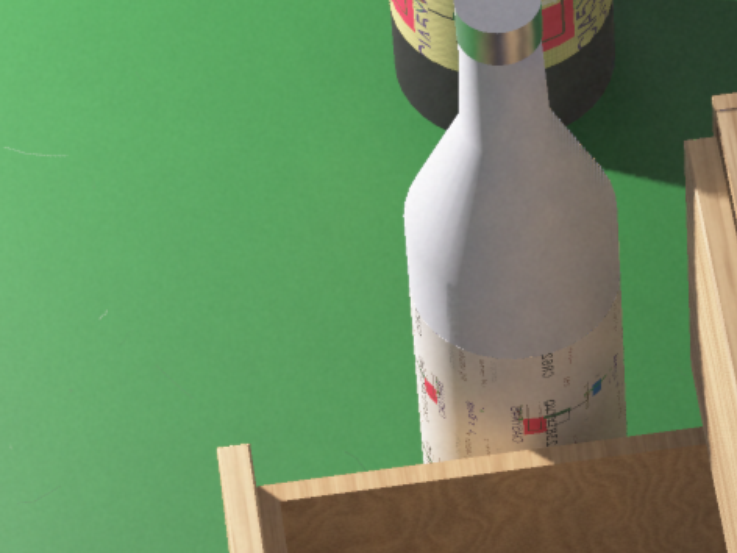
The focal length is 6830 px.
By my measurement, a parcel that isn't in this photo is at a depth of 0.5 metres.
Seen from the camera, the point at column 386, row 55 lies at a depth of 2.7 metres.
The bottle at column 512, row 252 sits 2.4 metres from the camera.
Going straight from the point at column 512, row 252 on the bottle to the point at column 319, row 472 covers 0.2 metres.
